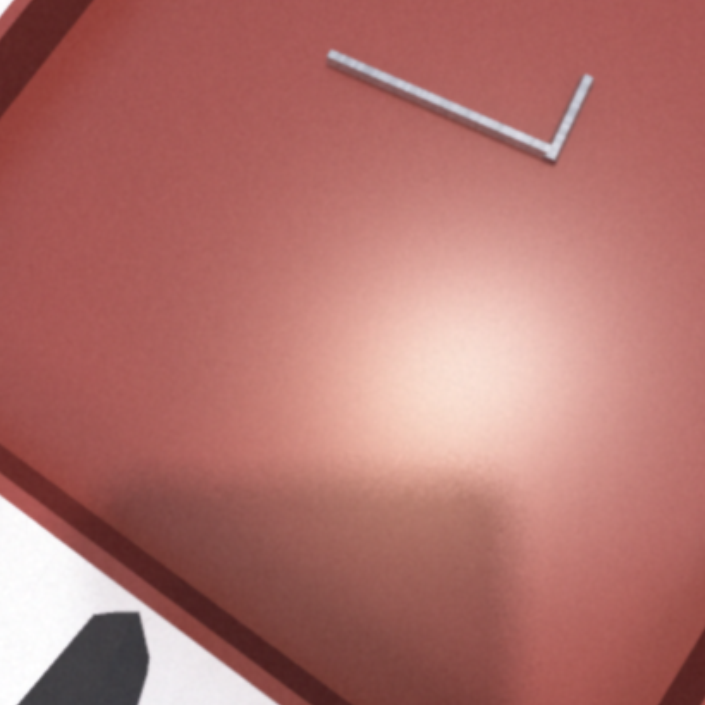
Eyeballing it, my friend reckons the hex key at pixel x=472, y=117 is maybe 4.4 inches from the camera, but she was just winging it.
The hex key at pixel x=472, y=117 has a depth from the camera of 5.7 inches.
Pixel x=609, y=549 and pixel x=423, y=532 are 1.3 inches apart.
